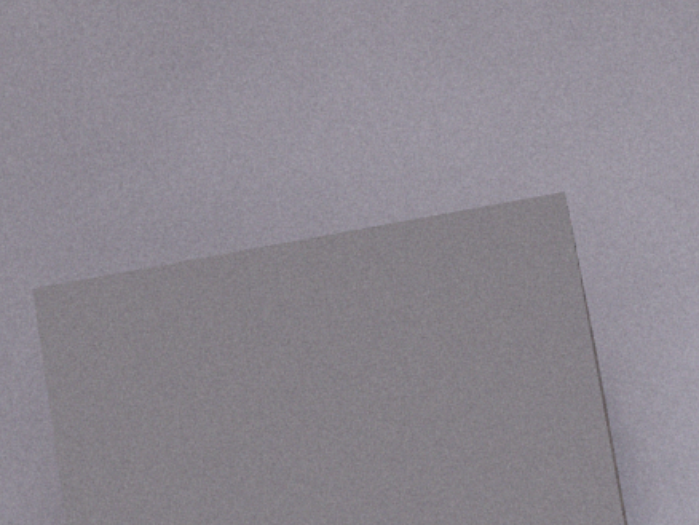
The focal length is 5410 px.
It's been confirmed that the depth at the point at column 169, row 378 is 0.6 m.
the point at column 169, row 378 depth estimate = 0.6 m
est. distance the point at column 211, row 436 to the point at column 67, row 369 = 0.018 m
